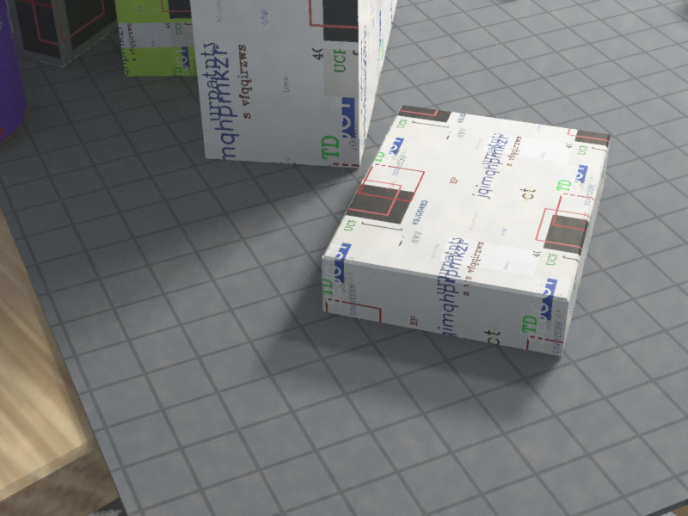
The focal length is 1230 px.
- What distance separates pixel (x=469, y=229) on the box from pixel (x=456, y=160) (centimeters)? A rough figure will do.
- 4 centimeters
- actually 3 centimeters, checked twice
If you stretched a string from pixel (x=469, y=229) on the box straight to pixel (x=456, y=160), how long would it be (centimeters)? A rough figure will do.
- 3 centimeters
